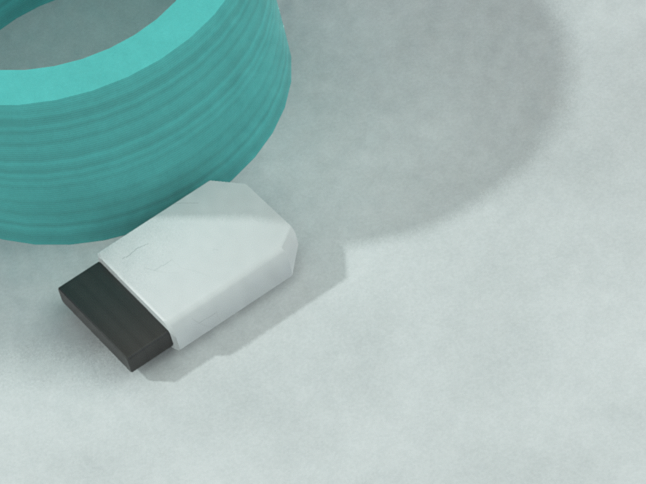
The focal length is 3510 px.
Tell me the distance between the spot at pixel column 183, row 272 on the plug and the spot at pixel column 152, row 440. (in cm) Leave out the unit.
4.2
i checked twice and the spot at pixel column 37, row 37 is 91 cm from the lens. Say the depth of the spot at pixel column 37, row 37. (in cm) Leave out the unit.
91
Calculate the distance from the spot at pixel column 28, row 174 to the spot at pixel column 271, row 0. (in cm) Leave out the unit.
7.7
